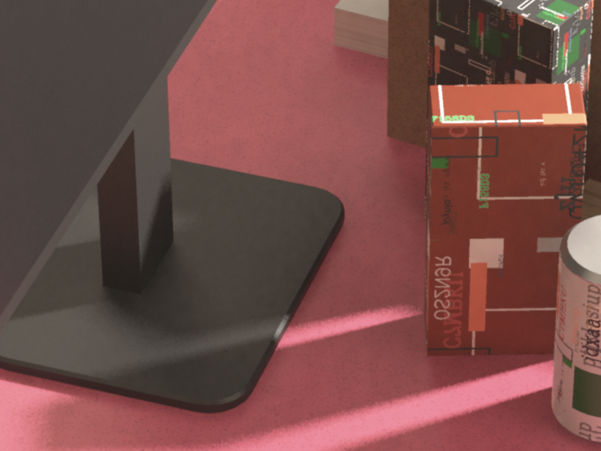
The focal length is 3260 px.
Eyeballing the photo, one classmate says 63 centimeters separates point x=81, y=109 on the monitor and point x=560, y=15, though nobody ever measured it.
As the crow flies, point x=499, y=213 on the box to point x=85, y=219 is 29 centimeters.
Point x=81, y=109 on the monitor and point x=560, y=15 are 30 centimeters apart.
